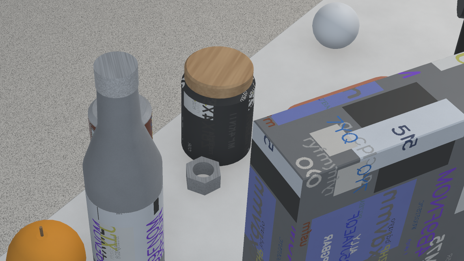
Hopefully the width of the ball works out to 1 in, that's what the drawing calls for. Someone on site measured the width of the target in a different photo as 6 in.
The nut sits 30 in from the camera.
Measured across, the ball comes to 2.1 in.
